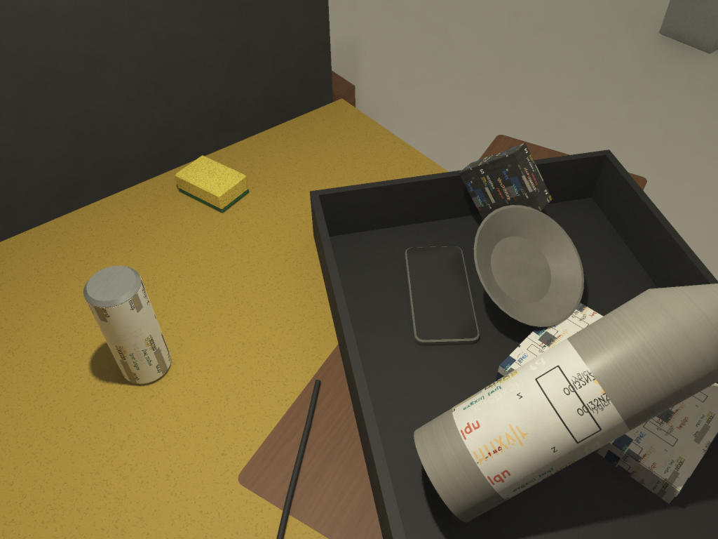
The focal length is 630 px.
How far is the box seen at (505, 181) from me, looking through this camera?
73.2 cm
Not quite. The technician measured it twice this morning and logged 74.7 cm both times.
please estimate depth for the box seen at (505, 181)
74.7 cm
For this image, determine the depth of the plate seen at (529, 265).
73 cm
